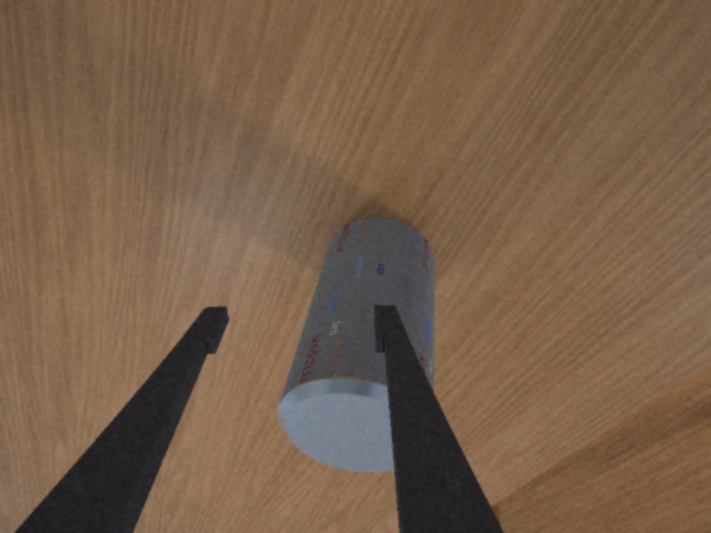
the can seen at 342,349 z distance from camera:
18.5 cm
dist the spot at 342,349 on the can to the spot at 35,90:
21.9 cm
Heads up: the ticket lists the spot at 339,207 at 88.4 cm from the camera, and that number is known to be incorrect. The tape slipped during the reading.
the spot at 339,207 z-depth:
26.5 cm
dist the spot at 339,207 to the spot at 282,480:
35.3 cm
